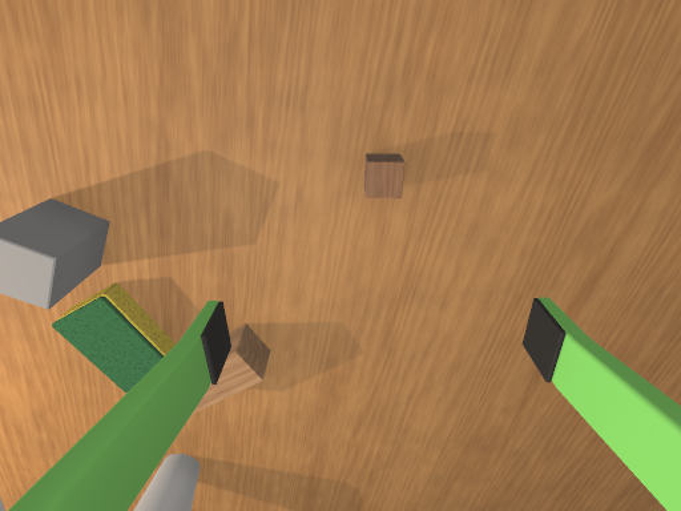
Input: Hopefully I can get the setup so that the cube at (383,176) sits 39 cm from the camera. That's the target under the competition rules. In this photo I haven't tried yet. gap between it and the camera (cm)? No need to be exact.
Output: 32 cm
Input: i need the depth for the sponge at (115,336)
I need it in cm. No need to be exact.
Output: 40 cm
